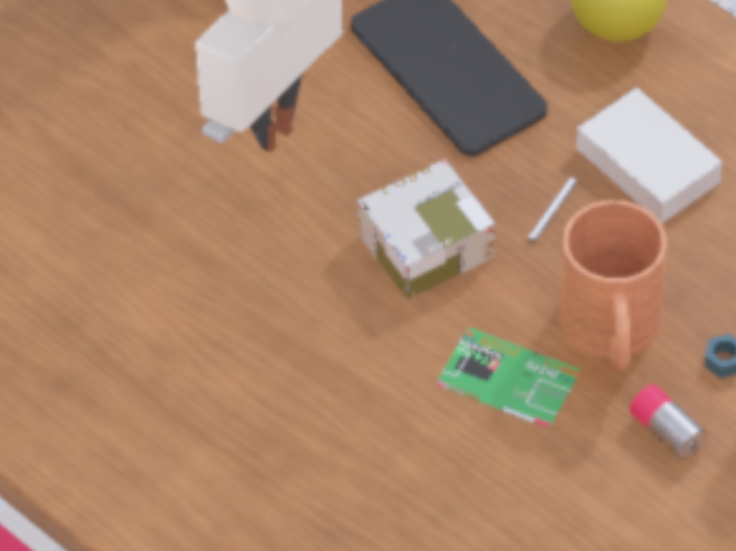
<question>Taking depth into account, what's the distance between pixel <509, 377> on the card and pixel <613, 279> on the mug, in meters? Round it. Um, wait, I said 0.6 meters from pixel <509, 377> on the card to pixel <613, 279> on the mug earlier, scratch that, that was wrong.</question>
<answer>0.1 meters.</answer>
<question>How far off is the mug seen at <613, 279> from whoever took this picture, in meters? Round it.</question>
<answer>2.9 meters.</answer>
